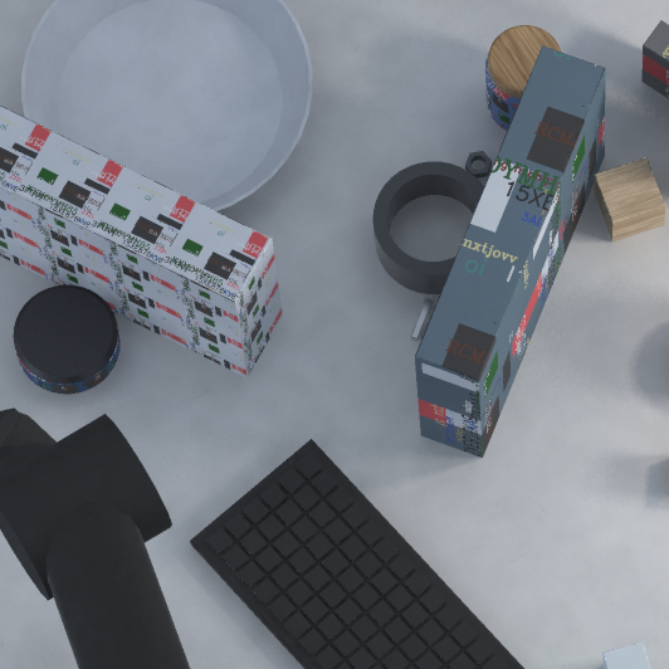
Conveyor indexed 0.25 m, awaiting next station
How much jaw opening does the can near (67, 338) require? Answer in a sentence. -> In reality, the can near (67, 338) is 0.09 m wide.
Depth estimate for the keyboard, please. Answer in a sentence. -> Along the camera's viewing axis, the keyboard is 5.04 m out.
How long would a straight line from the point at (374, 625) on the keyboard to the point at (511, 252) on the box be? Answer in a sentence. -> A straight line from the point at (374, 625) on the keyboard to the point at (511, 252) on the box would be 0.33 m long.
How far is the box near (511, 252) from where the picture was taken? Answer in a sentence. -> The range from the camera to the box near (511, 252) is 4.95 m.
